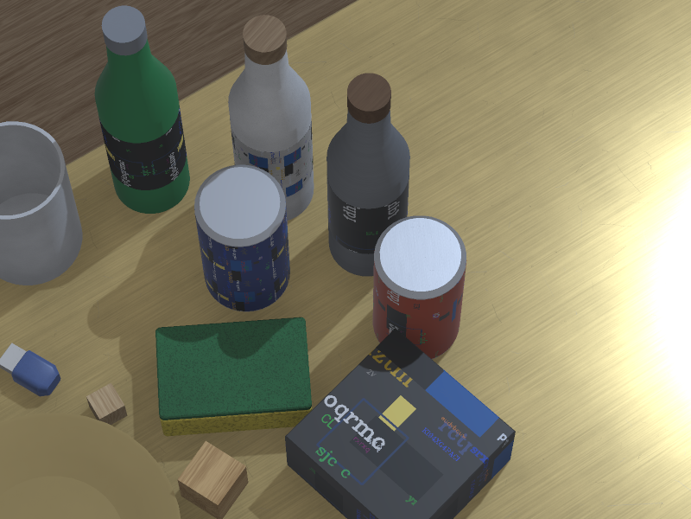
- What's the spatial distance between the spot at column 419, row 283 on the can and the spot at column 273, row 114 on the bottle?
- 0.16 m.
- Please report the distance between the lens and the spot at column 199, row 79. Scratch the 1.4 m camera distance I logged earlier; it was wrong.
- 2.42 m.
